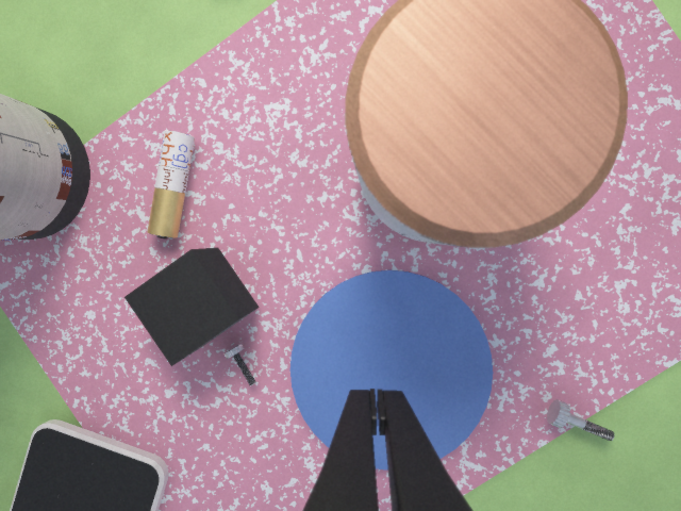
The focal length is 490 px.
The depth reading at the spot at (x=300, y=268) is 24.2 centimeters.
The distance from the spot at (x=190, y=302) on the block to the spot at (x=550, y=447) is 18.5 centimeters.
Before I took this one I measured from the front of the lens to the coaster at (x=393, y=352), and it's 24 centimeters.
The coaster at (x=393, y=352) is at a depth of 24 centimeters.
